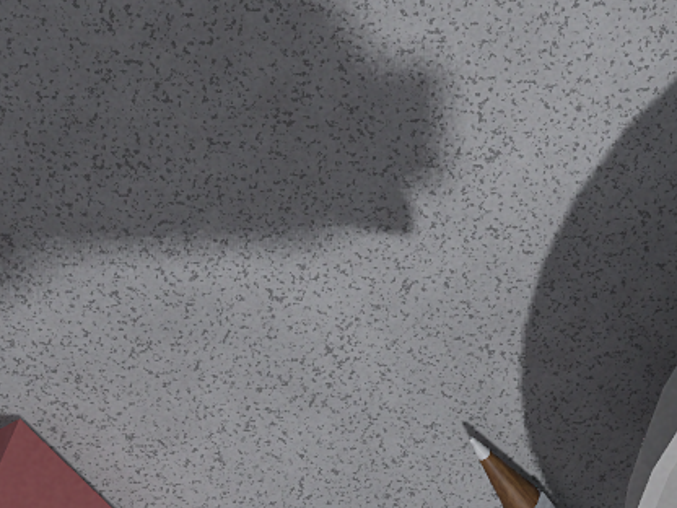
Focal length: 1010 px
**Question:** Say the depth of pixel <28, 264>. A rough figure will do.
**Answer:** around 0.21 m

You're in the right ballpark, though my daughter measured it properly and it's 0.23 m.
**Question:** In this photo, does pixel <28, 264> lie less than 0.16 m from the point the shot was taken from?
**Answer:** no

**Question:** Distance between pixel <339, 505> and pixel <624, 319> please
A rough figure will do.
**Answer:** around 0.09 m

